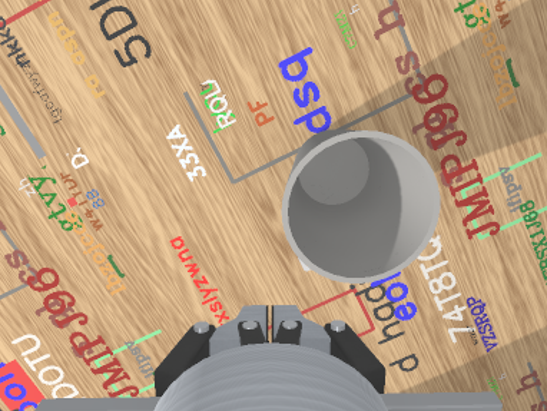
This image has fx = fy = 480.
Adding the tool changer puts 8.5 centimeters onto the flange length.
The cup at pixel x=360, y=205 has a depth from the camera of 31 centimeters.
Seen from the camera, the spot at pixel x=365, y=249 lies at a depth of 26.2 centimeters.
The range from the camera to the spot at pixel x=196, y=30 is 29.8 centimeters.
